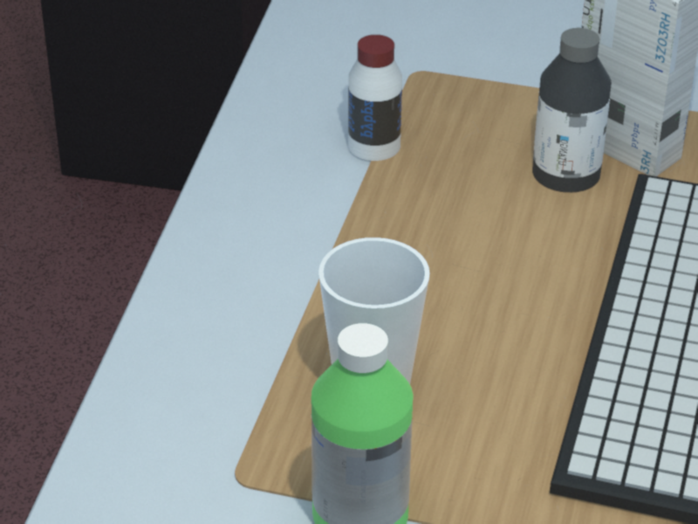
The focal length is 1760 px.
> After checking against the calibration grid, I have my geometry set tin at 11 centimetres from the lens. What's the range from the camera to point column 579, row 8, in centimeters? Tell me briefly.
The camera is 164.7 centimetres from point column 579, row 8.
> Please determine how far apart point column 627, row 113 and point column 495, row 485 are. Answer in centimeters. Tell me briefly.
Somewhere around 39.1 centimetres.
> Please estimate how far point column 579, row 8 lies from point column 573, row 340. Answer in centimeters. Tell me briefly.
It comes to 47.4 centimetres.
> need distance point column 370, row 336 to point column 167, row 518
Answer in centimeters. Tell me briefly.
My estimate is 20.1 centimetres.
